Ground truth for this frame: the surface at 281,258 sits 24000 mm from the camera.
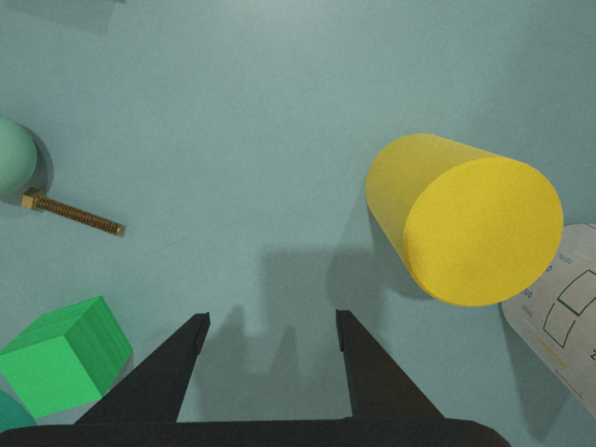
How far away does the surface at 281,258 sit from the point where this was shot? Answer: It looks closer to 192 mm, so I'd double-check that 24000 mm.
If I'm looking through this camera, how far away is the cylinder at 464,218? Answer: 113 mm
